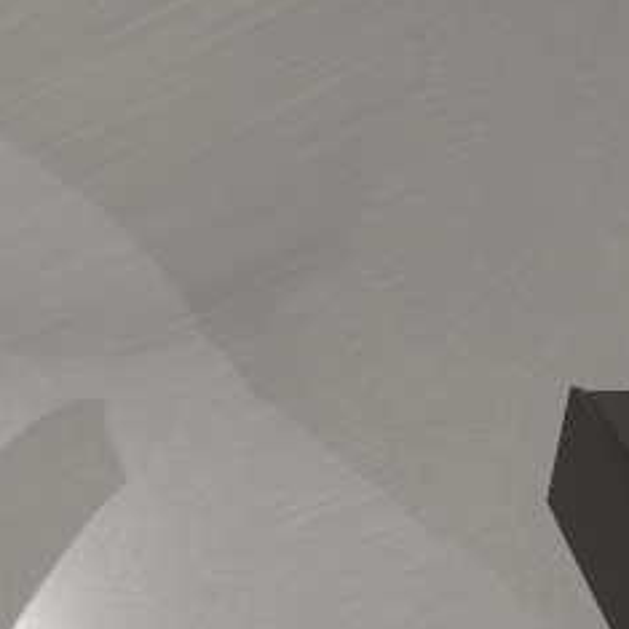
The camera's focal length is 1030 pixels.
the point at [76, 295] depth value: 13.2 cm
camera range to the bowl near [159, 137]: 11.7 cm
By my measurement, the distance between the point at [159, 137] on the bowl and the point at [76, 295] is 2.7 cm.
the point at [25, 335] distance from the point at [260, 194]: 3.8 cm
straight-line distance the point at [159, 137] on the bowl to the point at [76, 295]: 2.7 cm
